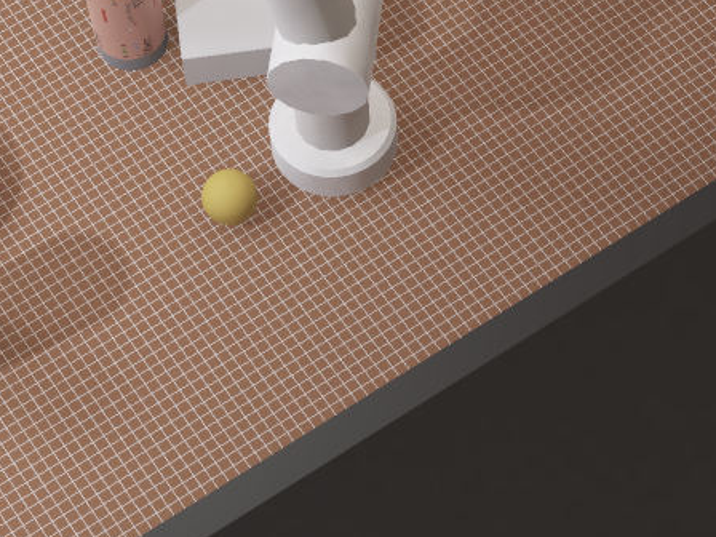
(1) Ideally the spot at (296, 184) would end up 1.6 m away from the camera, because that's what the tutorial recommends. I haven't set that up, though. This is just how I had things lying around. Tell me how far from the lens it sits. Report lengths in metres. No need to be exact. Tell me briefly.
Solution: Close to 1.8 m.
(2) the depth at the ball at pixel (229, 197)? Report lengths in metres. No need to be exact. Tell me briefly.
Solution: Close to 1.7 m.
